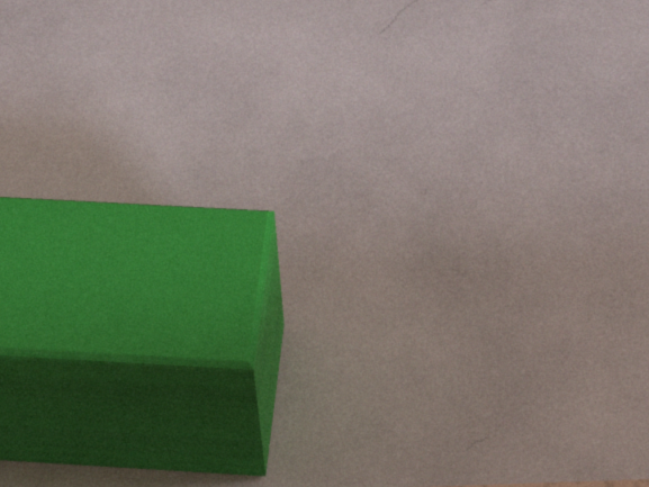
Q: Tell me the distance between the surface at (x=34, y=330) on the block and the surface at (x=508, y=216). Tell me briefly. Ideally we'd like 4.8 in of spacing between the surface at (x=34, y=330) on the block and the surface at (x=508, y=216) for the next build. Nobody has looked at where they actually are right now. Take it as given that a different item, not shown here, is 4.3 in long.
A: Around 4.2 in, point to point.
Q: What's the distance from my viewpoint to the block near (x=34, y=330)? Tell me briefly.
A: Somewhere near 13 in.
